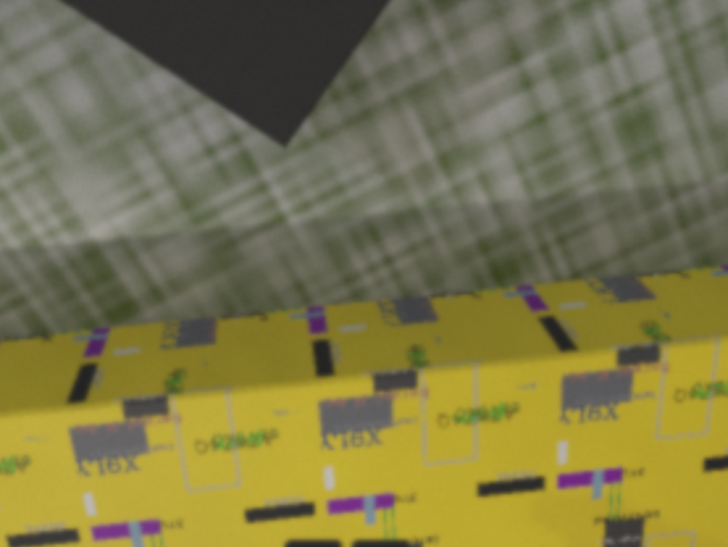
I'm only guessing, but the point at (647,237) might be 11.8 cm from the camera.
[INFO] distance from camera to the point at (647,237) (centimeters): 19.8
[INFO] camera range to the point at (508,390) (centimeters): 17.1
